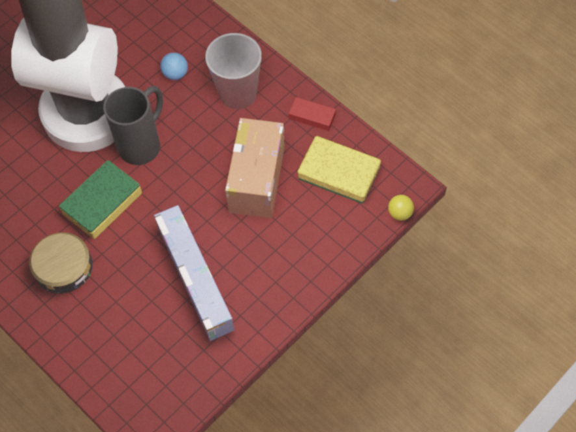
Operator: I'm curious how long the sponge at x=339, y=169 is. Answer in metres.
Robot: 0.11 meters.
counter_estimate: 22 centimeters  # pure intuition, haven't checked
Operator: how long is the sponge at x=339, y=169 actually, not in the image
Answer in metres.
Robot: 0.11 meters.
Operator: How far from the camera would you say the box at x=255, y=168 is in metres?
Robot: 1.42 meters.
